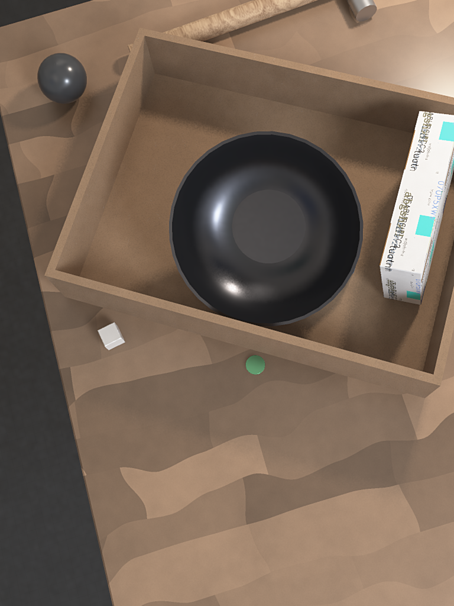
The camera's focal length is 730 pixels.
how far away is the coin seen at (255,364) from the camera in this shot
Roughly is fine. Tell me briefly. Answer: Approximately 77 centimetres.
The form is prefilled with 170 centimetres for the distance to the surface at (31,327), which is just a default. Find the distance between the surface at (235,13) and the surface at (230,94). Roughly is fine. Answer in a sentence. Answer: My estimate is 10 centimetres.
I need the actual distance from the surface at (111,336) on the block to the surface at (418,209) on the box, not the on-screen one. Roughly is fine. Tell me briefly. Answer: About 34 centimetres apart.
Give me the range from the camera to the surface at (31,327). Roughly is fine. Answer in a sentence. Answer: It's roughly 160 centimetres from the lens.
